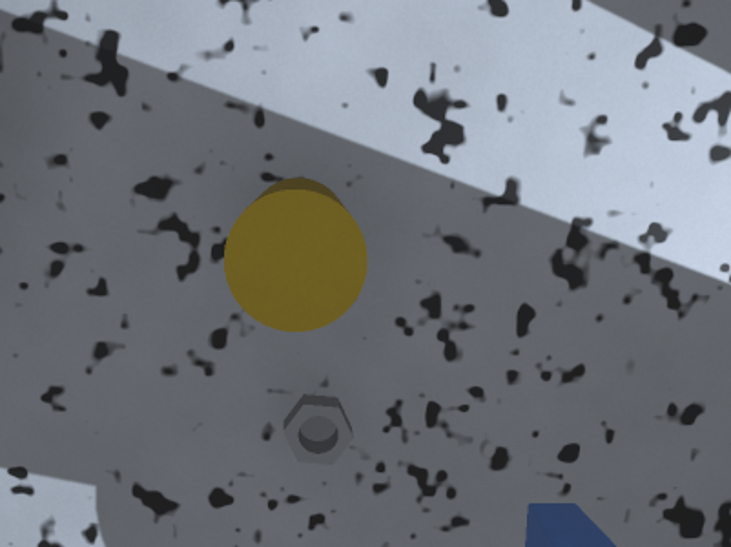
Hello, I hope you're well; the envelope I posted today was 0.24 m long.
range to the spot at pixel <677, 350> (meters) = 0.2
